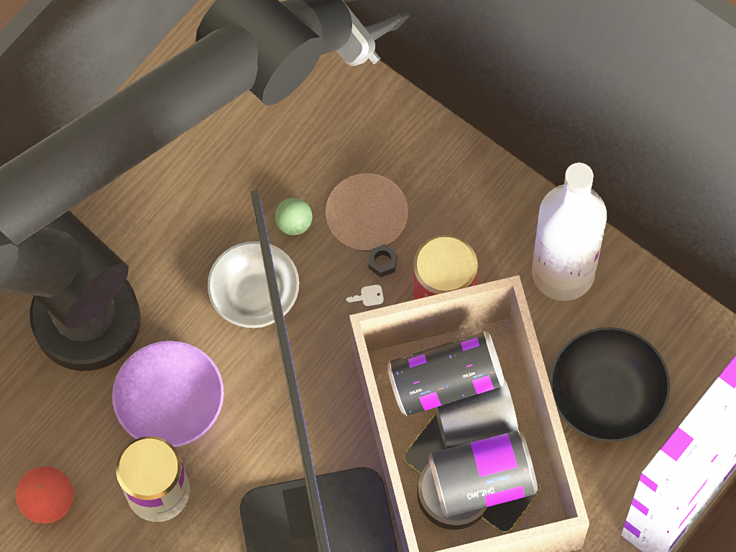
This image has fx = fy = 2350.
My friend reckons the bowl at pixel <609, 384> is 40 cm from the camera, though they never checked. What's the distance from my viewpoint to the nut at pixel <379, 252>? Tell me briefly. The nut at pixel <379, 252> is at a depth of 283 cm.
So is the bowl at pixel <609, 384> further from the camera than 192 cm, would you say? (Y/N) Y
